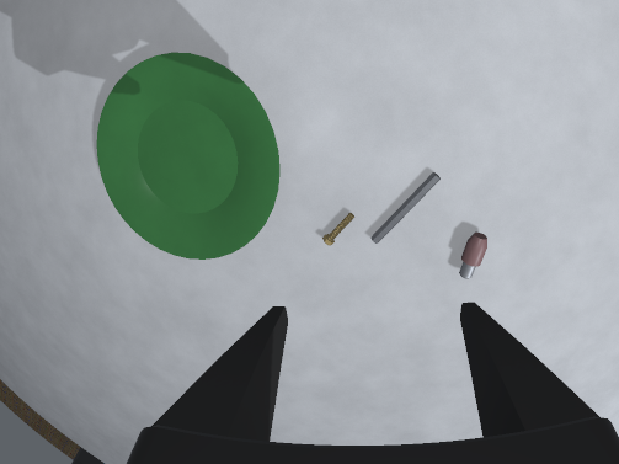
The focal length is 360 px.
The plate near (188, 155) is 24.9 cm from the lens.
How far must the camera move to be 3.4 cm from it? 21.5 cm
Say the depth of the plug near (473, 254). about 23.3 cm
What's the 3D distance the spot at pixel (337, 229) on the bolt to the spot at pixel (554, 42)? about 19.7 cm
